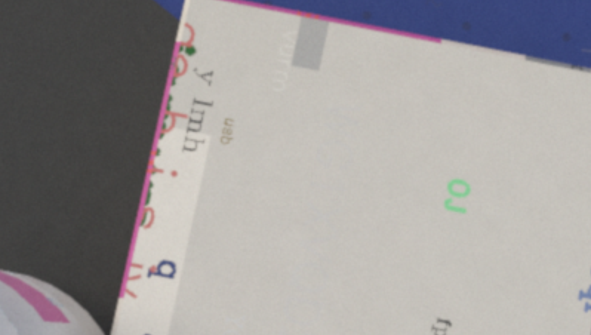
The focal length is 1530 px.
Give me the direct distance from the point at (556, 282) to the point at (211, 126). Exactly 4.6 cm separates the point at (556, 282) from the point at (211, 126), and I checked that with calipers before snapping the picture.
4.6 cm
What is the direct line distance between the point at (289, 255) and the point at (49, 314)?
~2.9 cm
